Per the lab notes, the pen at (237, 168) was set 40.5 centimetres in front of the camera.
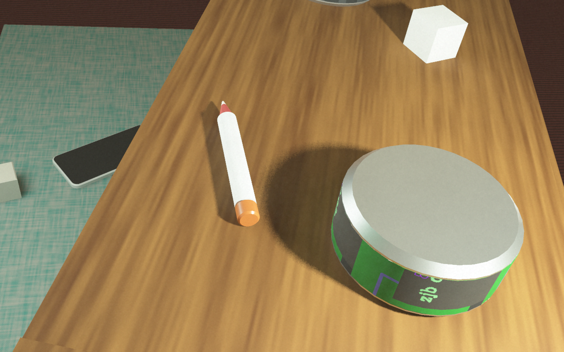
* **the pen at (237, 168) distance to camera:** 40.5 centimetres
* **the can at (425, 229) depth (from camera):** 34 centimetres
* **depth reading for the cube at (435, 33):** 55 centimetres
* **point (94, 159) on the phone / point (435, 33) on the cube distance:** 79.6 centimetres
